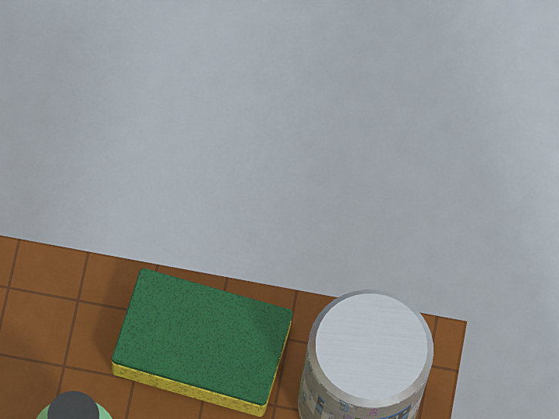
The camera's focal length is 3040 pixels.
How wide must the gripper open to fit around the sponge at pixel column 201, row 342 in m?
roughly 0.07m
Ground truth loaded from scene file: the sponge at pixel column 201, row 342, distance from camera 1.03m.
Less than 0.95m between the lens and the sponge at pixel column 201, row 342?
no
